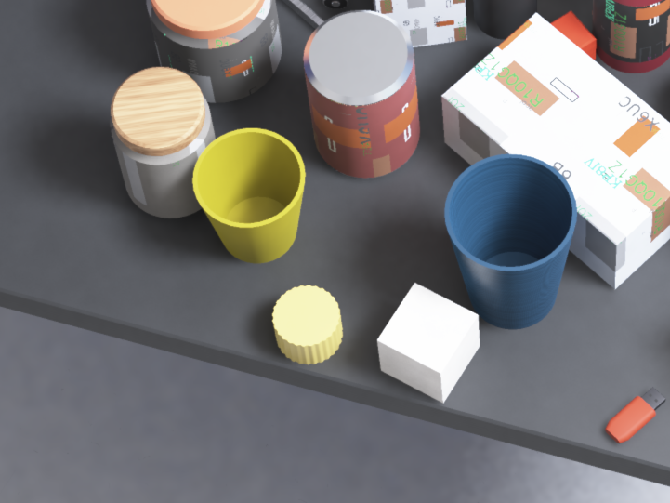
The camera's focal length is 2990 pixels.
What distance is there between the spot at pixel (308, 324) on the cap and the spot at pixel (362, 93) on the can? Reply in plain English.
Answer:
Looks like 0.16 m.
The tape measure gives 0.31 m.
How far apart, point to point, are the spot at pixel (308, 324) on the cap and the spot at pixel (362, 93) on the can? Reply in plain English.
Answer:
Straight line: 0.31 m.
